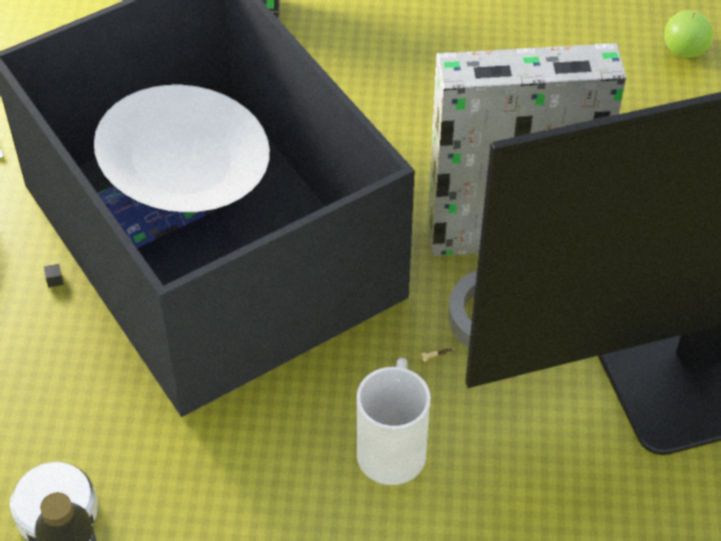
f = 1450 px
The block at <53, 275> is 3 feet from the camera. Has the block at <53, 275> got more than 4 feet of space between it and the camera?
Nope.
